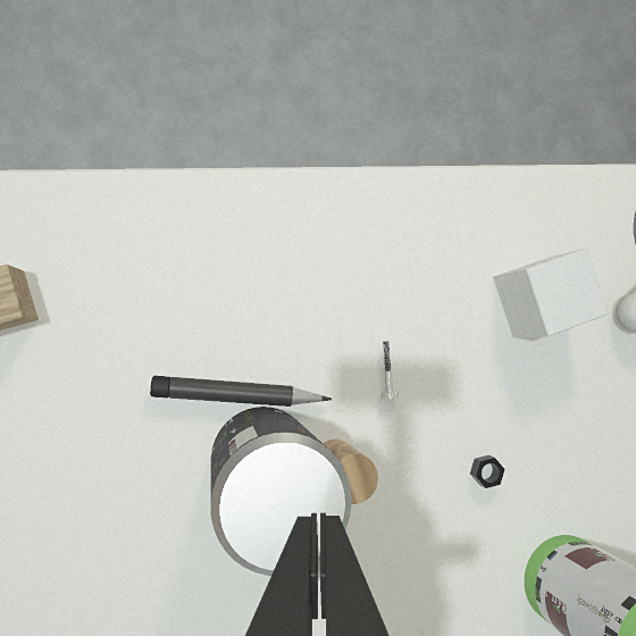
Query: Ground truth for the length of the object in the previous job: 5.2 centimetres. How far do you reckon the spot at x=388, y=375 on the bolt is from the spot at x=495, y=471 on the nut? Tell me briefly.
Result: I get 10.5 centimetres.
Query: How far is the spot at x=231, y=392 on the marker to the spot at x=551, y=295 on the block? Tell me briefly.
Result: roughly 21.6 centimetres
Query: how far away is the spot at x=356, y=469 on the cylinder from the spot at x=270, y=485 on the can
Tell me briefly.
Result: Roughly 8.8 centimetres in a straight line.
